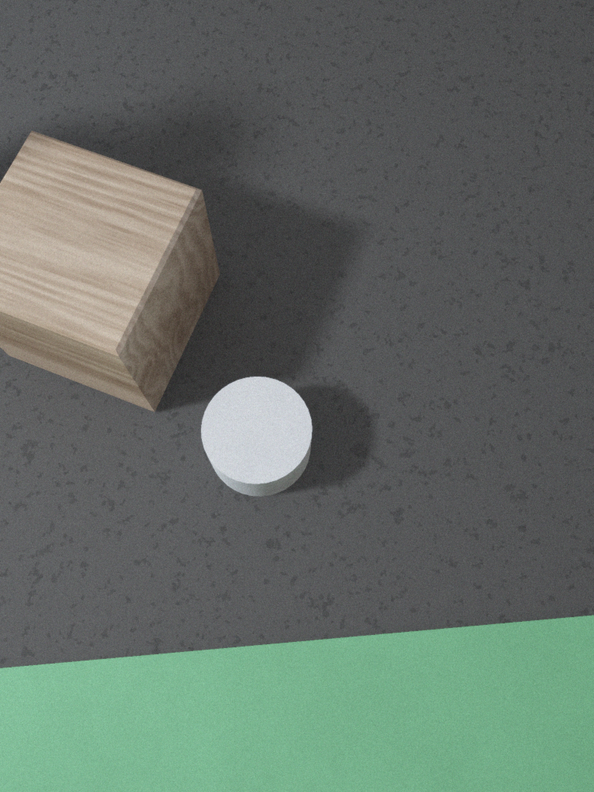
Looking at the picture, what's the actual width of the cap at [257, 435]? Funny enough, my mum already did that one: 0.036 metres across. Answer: 0.036 metres wide.
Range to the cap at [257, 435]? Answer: The depth is 0.241 metres.
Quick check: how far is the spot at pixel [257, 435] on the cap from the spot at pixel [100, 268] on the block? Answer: Straight line: 0.072 metres.
